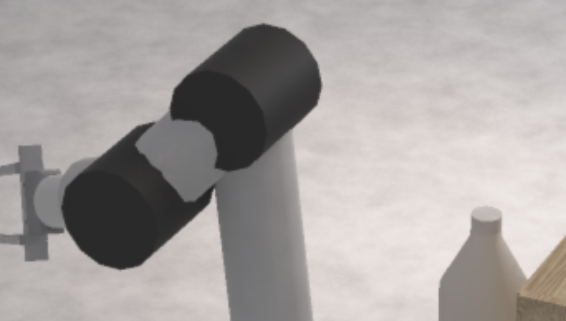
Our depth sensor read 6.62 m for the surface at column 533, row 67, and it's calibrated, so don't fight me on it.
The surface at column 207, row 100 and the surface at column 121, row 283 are 1.21 m apart.
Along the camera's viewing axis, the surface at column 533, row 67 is 6.62 m out.
